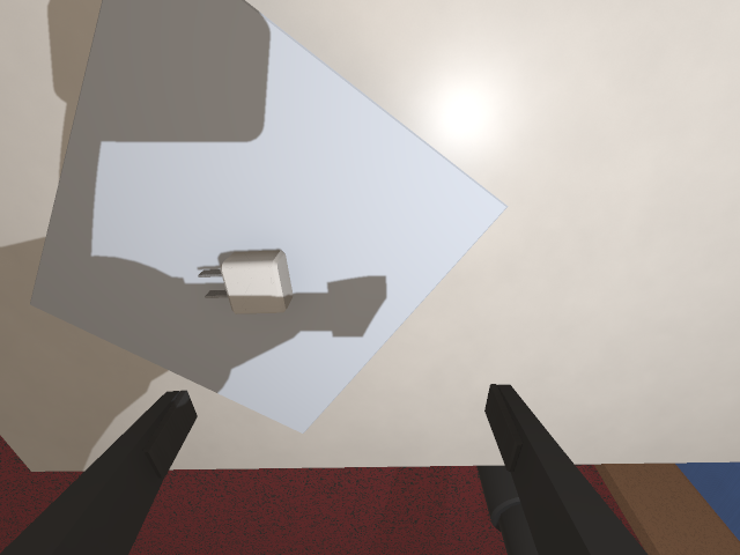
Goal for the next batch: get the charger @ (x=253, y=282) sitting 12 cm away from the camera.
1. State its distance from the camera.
17 cm.
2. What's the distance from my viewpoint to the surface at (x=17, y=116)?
24 cm.
